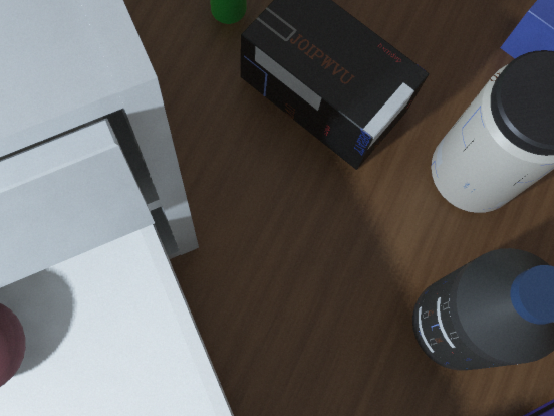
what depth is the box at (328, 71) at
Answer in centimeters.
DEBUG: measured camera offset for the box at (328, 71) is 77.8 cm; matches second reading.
77.8 cm.
